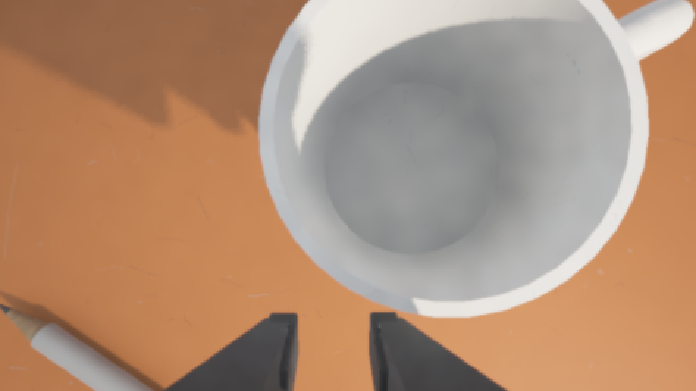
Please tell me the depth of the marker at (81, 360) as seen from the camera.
17.1 cm
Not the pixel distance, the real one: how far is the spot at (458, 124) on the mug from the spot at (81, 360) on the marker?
18.9 cm
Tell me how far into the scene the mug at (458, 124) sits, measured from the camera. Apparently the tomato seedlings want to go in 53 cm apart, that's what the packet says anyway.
17.1 cm
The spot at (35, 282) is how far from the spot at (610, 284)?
25.2 cm
